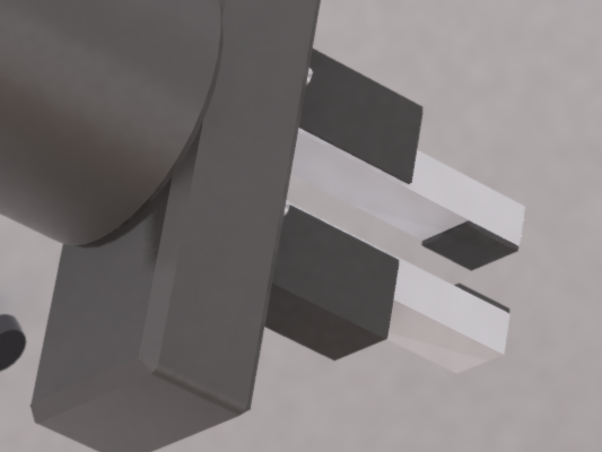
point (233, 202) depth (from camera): 35.5 inches
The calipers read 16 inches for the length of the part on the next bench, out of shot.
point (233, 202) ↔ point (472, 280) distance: 45 inches
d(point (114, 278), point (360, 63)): 38.9 inches
